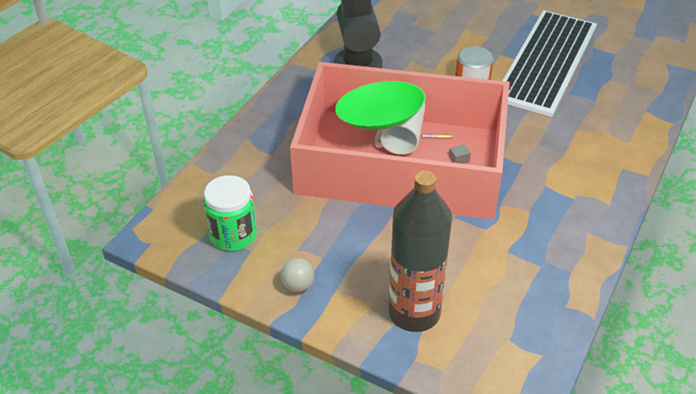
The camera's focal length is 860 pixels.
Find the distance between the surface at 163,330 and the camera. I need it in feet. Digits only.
7.4
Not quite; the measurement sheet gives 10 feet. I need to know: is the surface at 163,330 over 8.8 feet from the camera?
yes
